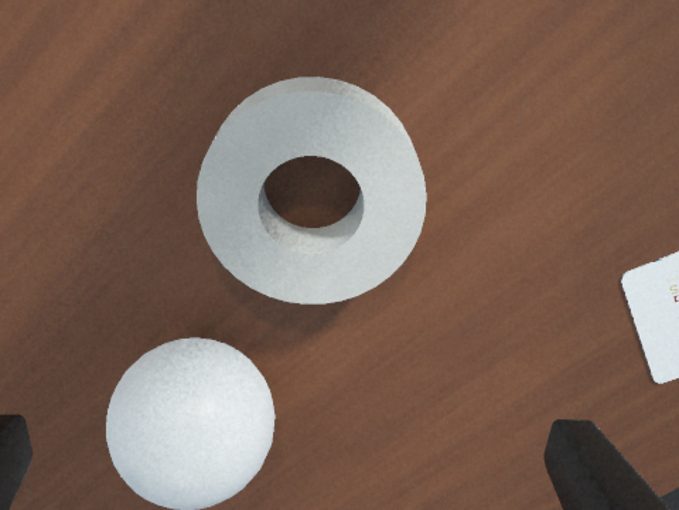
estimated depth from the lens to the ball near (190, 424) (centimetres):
18.4
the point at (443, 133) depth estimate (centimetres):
19.5
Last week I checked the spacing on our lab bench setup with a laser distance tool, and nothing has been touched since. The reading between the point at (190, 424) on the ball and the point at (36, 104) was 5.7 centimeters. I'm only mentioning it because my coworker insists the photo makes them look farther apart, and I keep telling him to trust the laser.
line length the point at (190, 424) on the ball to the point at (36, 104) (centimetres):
5.7
